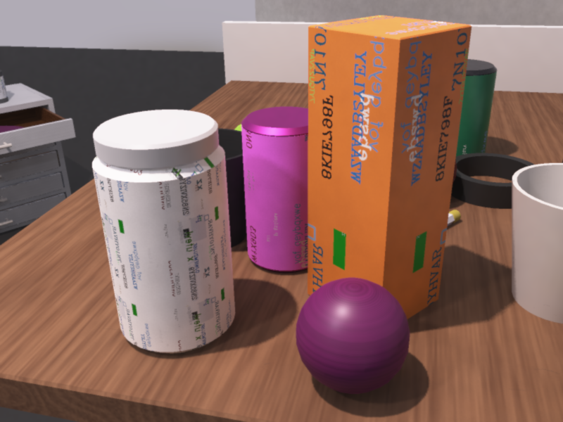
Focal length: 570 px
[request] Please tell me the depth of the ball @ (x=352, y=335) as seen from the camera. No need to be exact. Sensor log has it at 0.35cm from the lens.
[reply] Roughly 30cm. The 0.35cm figure must have the wrong number or unit.
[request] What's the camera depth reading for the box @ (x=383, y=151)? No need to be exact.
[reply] The depth is 33cm.
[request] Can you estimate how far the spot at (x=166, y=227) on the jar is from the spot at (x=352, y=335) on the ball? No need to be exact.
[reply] Roughly 12cm in a straight line.
